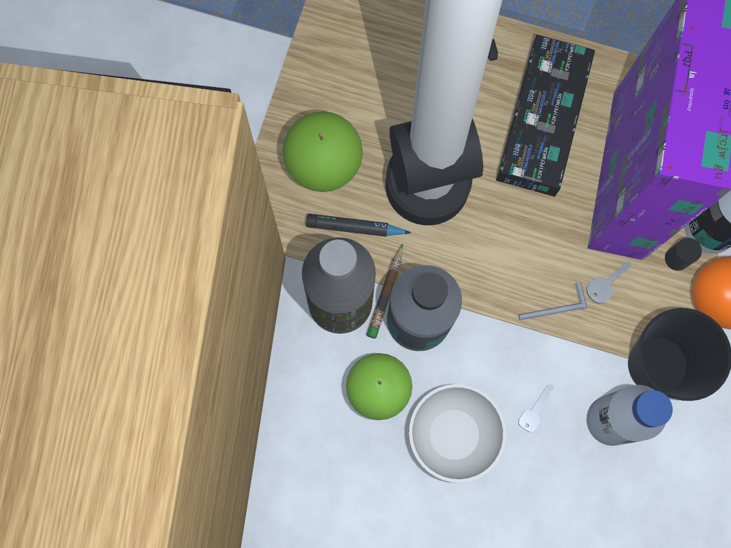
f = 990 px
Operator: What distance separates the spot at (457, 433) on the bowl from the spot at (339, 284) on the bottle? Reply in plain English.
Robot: Close to 225 millimeters.
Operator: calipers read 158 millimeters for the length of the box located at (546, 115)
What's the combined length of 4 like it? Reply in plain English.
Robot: That would be 632 millimeters.
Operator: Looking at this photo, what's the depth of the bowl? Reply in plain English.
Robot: 944 millimeters from the camera.
